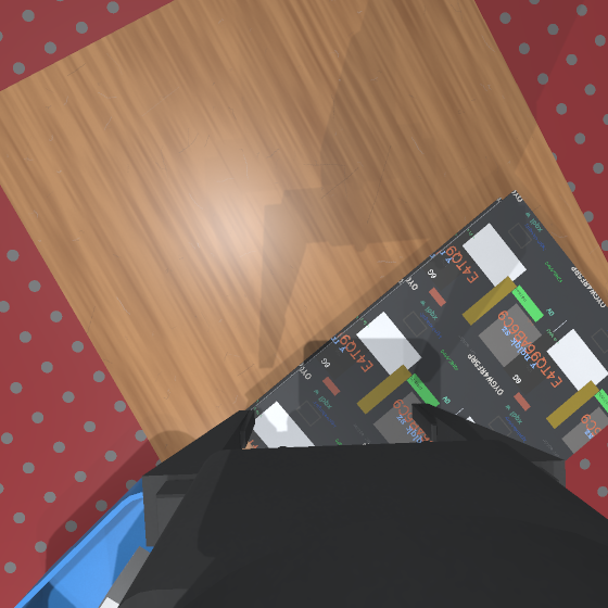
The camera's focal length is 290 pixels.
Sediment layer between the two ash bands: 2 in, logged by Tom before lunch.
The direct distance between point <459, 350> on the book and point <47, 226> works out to 8 in.
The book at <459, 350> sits 6 in from the camera.
